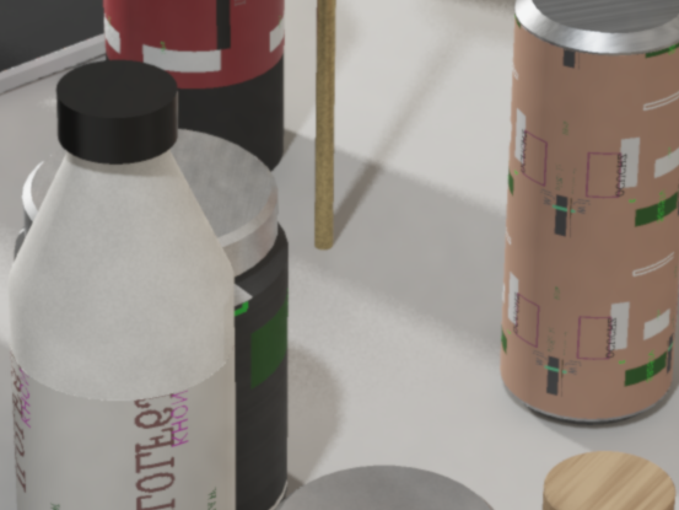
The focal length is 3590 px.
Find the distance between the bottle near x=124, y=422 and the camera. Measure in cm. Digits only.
90.5
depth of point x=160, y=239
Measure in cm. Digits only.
89.2
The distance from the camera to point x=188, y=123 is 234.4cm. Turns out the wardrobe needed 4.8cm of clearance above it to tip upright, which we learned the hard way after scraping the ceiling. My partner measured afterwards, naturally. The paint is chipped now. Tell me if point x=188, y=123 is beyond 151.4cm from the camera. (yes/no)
yes
